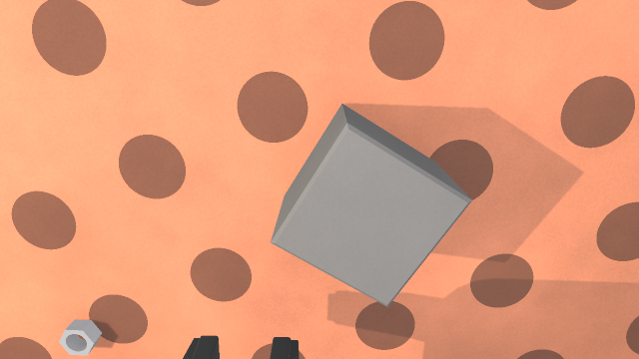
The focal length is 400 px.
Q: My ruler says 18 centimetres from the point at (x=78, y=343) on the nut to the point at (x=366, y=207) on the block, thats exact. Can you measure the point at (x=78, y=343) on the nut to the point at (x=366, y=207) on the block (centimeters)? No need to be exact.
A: 18 centimetres
